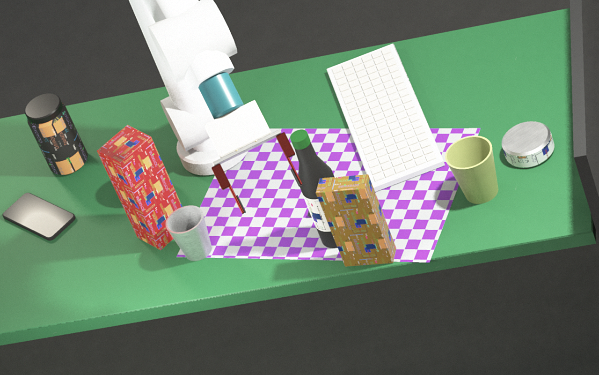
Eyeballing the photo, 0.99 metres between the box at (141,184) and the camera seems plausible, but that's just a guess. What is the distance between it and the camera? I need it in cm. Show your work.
True size ≈ 9.5 cm
Endpoints: (119, 199), (168, 176)
Size in pixels = √((168 − 119)² + (199 − 176)²) = 54 px
Focal length ≈ 2550 px
Distance = focal length × true size ÷ size in pixels = 2550 × 9.5 ÷ 54 = 448.6 cm
